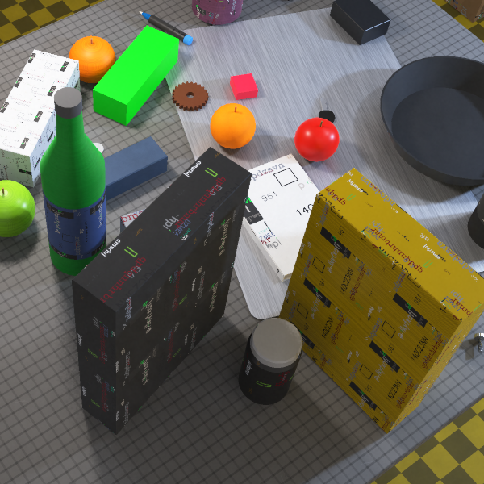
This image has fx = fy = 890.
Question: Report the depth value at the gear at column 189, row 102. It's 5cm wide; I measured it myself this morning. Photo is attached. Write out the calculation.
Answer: True span ≈ 5.0 cm, as given
Edges: (172, 96), (207, 96)
Span in pixels = 207 - 172 = 35 px
Depth = focal length · true span / span in pixels = 890 · 5.0 / 35 = 127.1 cm
